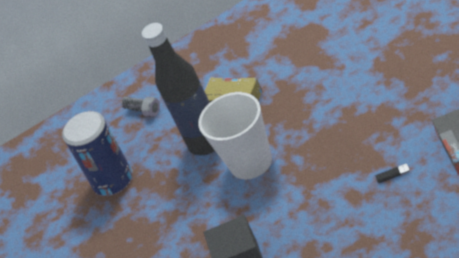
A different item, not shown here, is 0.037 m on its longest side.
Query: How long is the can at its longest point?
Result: 0.13 m
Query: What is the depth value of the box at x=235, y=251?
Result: 1.91 m
